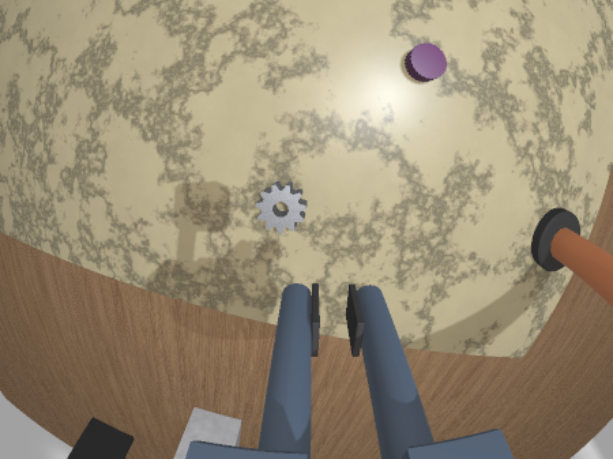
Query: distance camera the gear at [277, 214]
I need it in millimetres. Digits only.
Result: 300
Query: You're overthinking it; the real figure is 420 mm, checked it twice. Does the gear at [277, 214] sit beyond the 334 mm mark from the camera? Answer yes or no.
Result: yes
